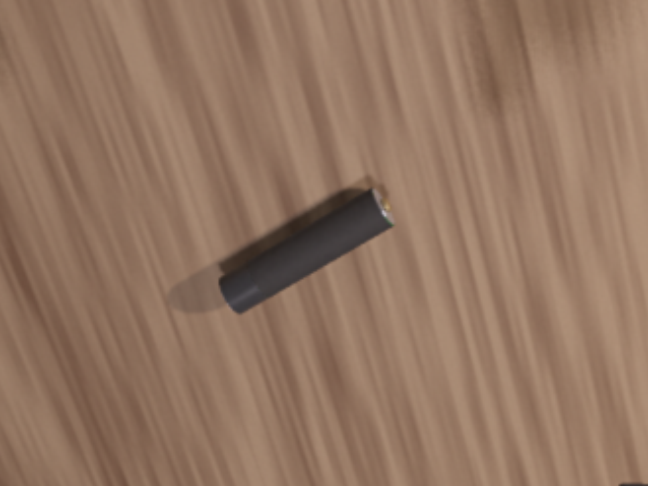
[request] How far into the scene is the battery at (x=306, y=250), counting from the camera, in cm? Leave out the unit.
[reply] 24.8
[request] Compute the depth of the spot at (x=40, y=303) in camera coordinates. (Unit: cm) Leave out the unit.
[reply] 26.6
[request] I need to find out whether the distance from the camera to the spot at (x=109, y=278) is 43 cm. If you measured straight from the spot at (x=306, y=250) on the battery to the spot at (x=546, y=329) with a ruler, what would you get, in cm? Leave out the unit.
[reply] 6.6
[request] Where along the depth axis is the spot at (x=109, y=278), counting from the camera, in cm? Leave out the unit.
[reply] 26.3
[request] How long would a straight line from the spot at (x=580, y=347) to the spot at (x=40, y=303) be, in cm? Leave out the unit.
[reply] 13.6
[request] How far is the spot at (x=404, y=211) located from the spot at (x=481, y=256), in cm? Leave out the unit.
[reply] 2.2
